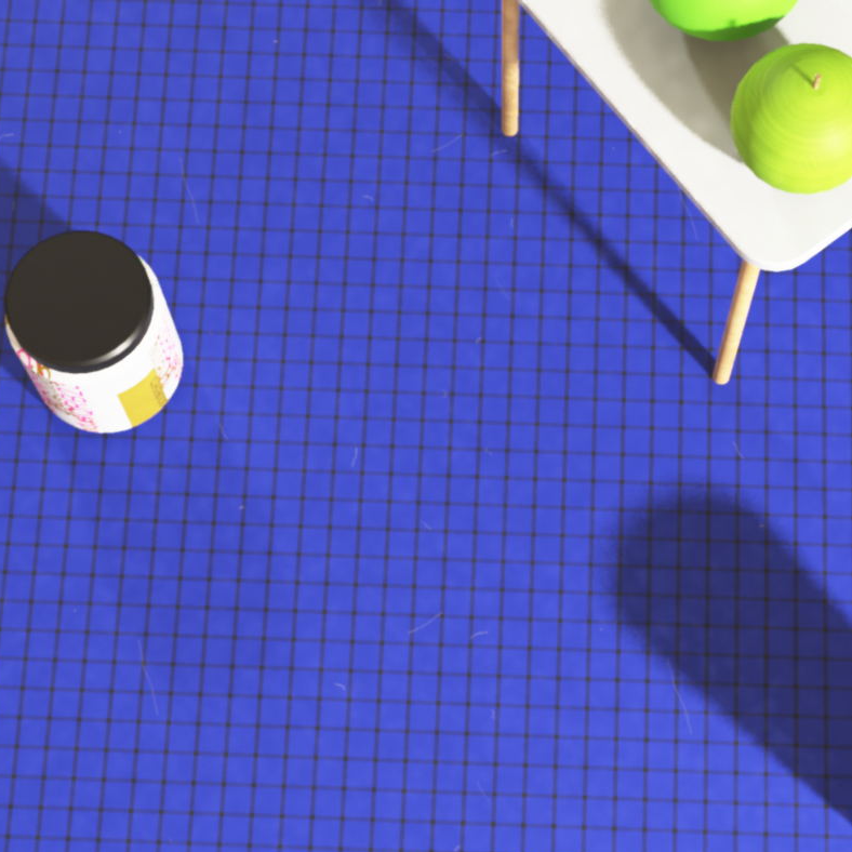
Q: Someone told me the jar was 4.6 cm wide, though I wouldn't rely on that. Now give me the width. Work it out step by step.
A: Depth ~ 118.0 cm
Endpoints: (20, 358), (166, 303)
Apparent size = sqrt((166 - 20)**2 + (358 - 303)**2) = 156 px
Focal length ~ 2280 px
True size = depth * apparent size / focal length = 118.0 * 156 / 2280 = 8.1 cm
